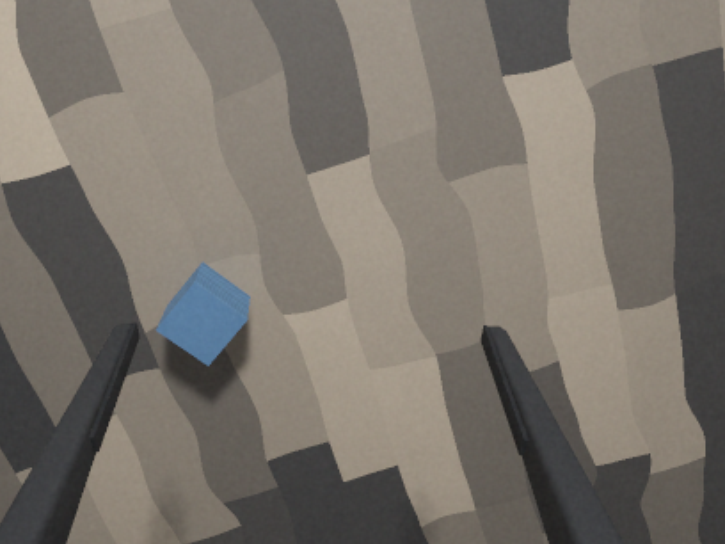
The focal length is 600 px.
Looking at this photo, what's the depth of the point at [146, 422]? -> 22.1 centimetres
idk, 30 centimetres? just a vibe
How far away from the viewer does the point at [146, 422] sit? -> 22.1 centimetres
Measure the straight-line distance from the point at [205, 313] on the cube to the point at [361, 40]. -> 9.9 centimetres
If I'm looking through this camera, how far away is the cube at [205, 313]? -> 18.8 centimetres
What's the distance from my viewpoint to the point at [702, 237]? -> 22.5 centimetres
